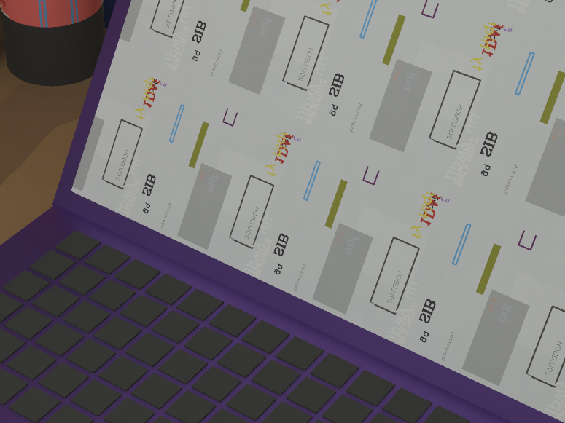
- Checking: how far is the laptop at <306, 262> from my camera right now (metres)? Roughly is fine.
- Around 0.7 metres
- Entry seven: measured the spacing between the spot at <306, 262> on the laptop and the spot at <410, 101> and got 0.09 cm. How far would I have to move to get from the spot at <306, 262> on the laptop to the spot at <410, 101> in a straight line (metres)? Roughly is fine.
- I think there's been a mix-up: it looks like 0.09 metres, not 0.09 cm.
